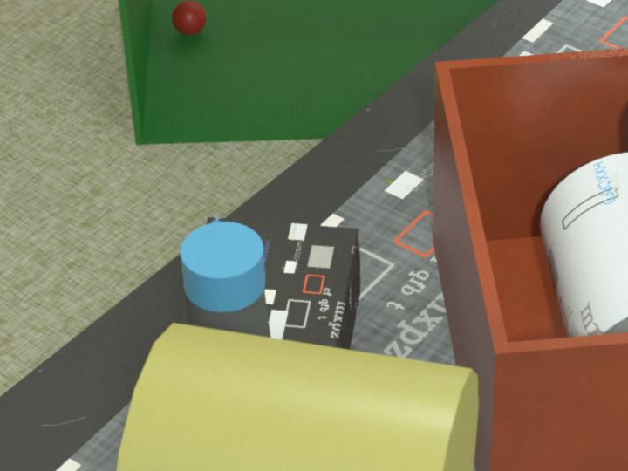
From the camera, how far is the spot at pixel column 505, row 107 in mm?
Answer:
Around 1000 mm.
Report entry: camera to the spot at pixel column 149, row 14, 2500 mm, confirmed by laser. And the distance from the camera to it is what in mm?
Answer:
It's 2500 mm away.
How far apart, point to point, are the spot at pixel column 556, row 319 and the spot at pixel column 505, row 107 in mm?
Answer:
111 mm
